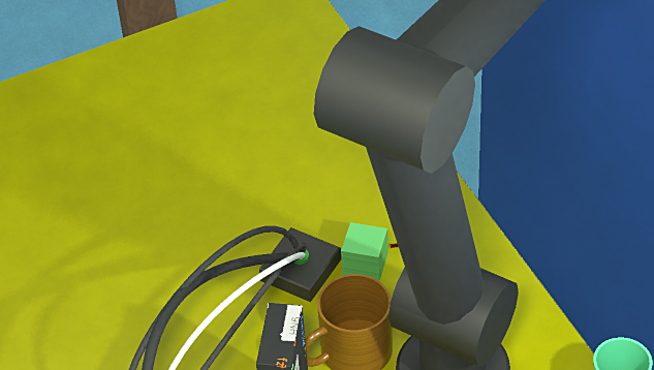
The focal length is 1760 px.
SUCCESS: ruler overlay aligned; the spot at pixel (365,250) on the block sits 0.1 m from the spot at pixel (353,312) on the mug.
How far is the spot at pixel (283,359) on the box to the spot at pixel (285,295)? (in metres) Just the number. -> 0.35
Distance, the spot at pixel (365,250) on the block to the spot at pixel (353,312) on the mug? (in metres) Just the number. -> 0.1
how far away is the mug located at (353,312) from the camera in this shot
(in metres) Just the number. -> 2.66
